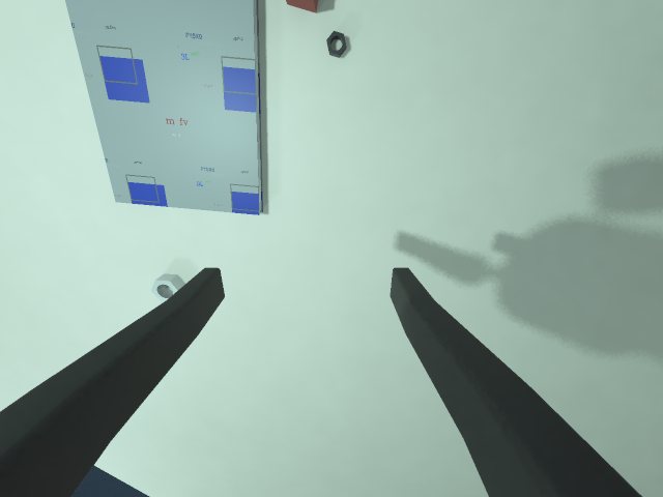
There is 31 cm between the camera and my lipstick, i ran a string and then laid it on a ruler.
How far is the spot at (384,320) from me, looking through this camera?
35 cm
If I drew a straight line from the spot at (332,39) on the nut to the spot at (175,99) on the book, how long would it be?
16 cm
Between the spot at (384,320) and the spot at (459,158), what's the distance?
22 cm
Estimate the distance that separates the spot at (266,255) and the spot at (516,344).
37 cm
